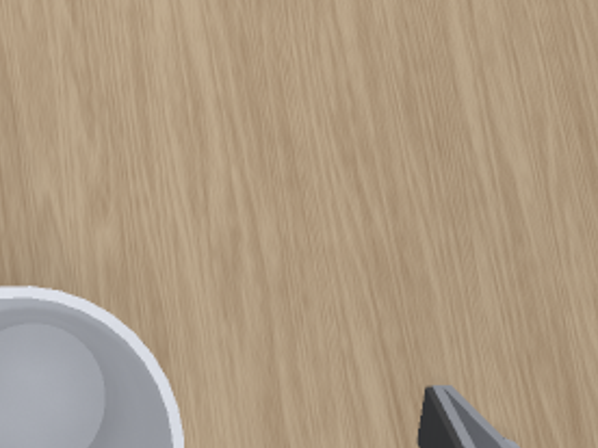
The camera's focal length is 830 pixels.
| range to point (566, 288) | 14.7 inches. |
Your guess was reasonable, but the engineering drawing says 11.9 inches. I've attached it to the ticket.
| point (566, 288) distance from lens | 11.9 inches. |
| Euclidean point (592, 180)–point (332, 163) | 3.6 inches. |
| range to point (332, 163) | 11.1 inches. |
